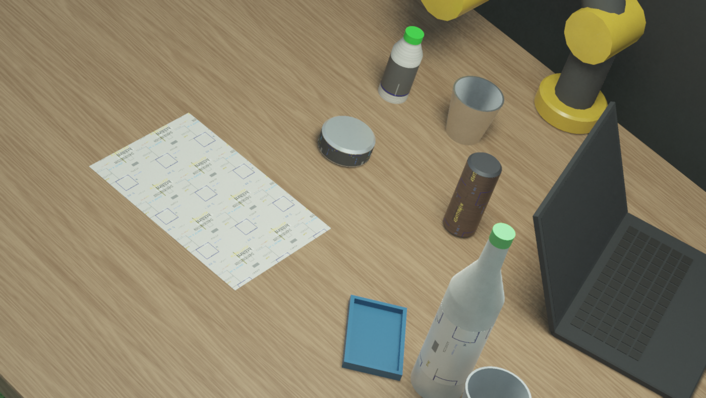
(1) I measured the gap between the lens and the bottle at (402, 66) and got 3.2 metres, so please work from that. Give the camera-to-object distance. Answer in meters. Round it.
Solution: 3.2 metres
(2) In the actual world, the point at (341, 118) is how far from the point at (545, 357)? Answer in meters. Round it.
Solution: Approx. 0.5 metres
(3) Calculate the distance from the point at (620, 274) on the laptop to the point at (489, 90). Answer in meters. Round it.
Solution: Approx. 0.4 metres
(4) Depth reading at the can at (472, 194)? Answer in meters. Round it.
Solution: Approx. 3 metres
